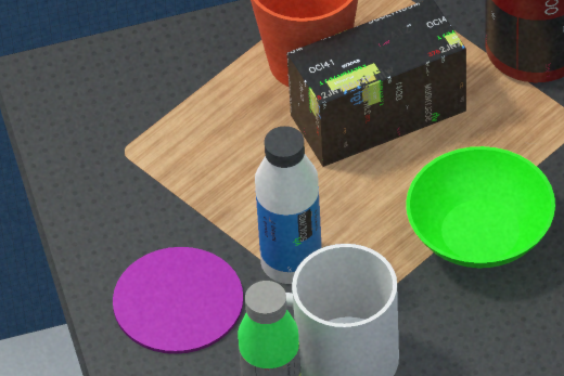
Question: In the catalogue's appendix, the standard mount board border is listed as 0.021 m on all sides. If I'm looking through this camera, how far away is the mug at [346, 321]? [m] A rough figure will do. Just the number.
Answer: 3

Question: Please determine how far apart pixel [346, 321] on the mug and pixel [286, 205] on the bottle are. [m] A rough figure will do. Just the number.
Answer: 0.1

